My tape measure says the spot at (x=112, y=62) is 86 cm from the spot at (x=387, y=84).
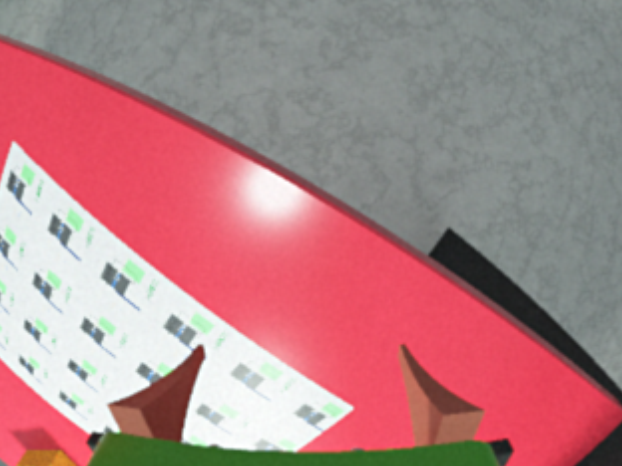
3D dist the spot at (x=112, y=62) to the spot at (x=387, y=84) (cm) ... 86
